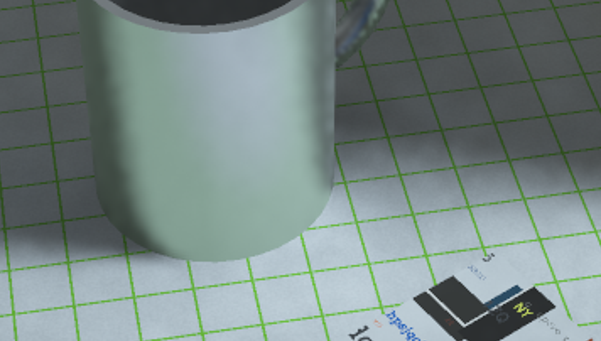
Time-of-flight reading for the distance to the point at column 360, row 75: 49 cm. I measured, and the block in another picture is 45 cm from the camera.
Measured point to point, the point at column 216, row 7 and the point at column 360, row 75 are 5 cm apart.
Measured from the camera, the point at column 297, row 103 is 42 cm away.
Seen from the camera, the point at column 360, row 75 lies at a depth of 49 cm.
